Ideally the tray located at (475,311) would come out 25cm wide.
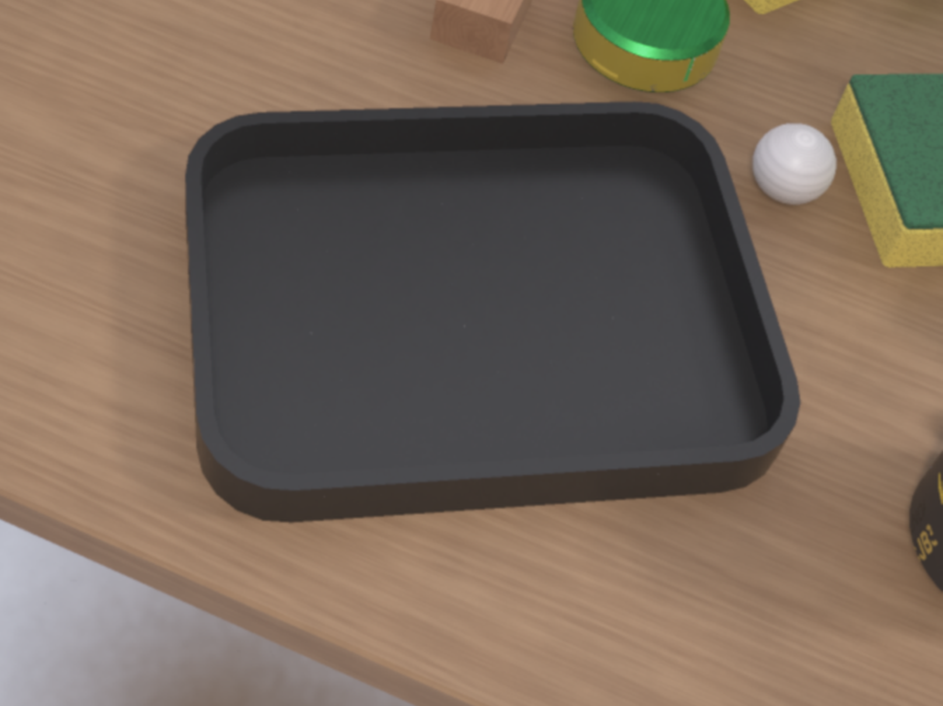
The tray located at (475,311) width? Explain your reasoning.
Distance from the camera ≈ 75.0 cm
Opposite edges: (191, 321), (768, 293)
Span in pixels = √((768 - 191)² + (321 - 293)²) = 578 px
Focal length ≈ 1590 px
Physical span = distance from the camera × span in pixels / focal length = 75.0 × 578 / 1590 = 27.3 cm
